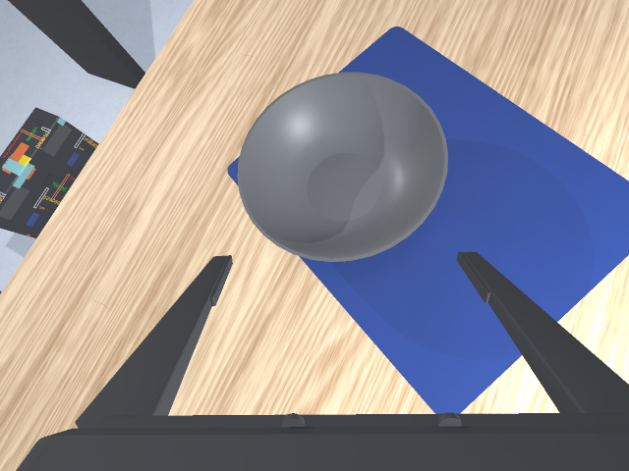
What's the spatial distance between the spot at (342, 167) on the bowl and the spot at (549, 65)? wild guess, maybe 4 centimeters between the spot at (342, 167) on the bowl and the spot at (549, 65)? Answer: 24 centimeters
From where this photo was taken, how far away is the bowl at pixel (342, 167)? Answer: 36 centimeters
